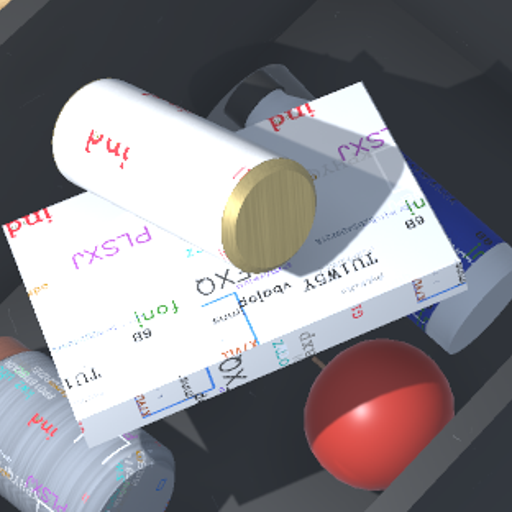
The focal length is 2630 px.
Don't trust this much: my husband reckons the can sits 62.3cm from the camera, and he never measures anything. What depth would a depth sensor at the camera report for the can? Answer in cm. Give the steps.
Real size ≈ 5.2 cm
Endpoints: (157, 226), (209, 122)
Size in the image = √((209 - 157)² + (226 - 122)²) = 116 px
Distance = focal length · real size / size in the image = 2630 · 5.2 / 116 = 117.9 cm
